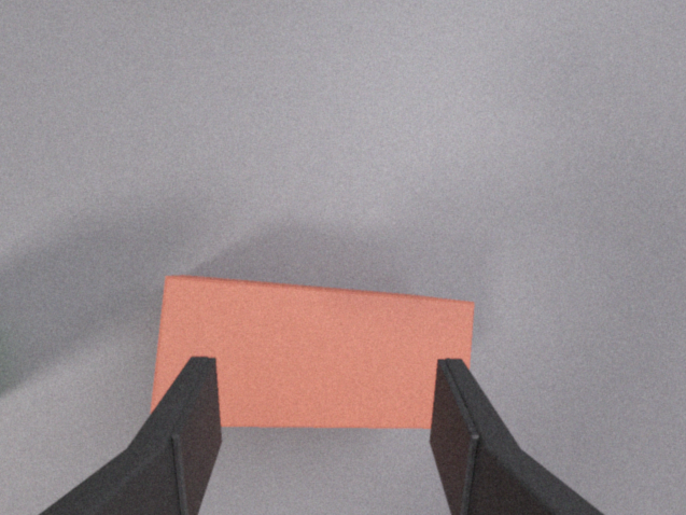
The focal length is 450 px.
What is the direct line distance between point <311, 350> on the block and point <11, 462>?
16.4 cm

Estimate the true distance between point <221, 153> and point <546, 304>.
22.2 cm

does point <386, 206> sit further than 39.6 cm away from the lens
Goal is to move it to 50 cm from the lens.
No

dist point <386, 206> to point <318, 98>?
7.4 cm

